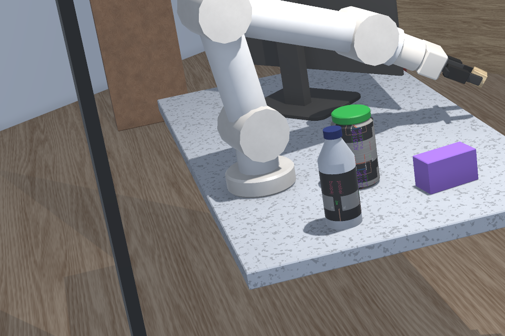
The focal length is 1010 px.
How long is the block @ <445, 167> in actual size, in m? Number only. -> 0.11
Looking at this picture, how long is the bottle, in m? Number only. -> 0.17
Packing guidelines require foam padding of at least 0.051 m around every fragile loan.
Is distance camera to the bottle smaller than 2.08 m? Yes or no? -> yes
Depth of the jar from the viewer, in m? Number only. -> 1.75
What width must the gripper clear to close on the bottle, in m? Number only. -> 0.06
